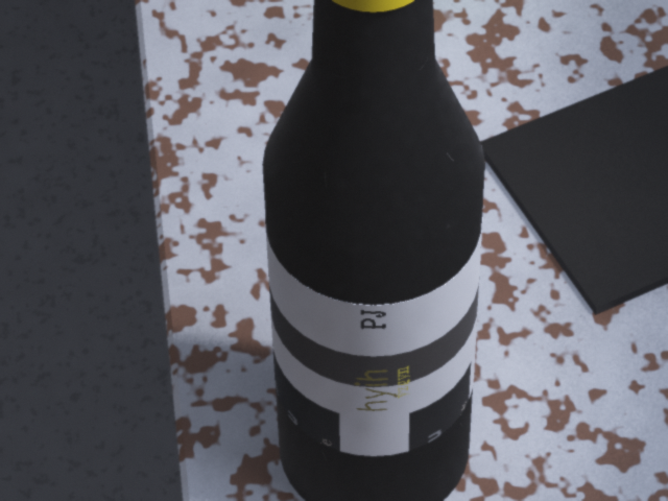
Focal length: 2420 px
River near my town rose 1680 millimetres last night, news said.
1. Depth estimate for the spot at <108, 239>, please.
Roughly 1942 millimetres from the viewpoint.
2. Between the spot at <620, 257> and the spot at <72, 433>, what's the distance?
roughly 1081 millimetres
